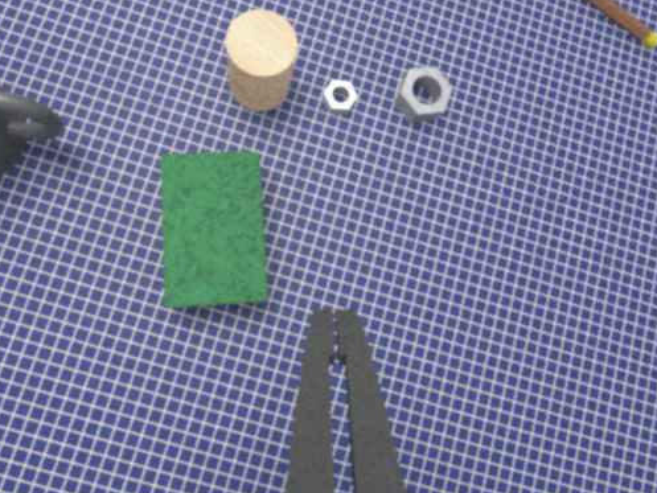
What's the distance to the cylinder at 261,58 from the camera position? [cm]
26.8 cm.
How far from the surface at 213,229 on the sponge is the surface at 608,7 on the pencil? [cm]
33.7 cm.
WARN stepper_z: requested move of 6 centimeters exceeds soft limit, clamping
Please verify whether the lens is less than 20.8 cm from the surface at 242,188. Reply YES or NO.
NO.
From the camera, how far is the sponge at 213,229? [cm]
27.3 cm.
